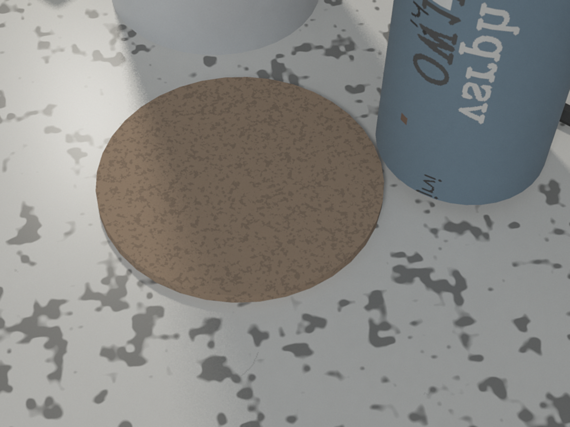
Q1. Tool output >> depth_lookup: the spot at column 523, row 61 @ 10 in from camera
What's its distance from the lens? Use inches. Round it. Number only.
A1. 10

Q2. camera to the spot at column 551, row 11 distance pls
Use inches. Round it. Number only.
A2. 10

